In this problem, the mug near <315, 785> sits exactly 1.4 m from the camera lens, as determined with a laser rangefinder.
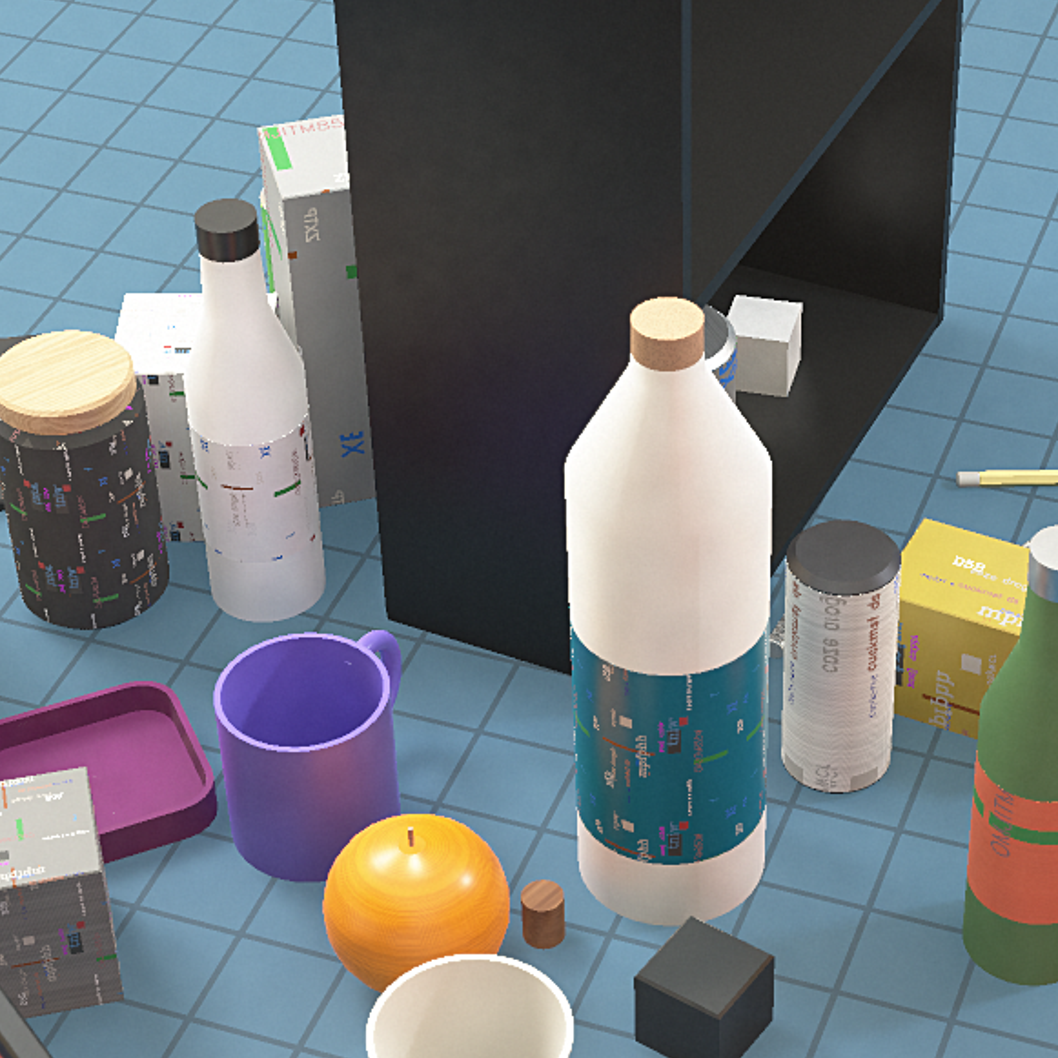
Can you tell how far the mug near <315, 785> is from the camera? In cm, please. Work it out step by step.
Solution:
Distance from the camera ≈ 140.0 cm (from the question)
Answer: 140.0 cm
